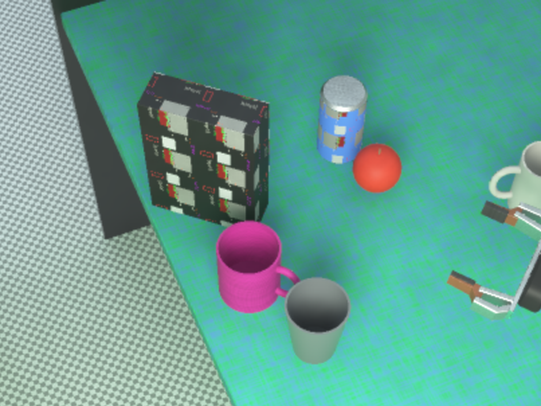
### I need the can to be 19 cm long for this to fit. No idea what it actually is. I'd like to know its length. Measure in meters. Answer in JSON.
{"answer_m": 0.13}

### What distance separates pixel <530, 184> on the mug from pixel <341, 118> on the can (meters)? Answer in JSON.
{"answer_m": 0.28}

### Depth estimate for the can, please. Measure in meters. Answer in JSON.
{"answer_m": 1.47}

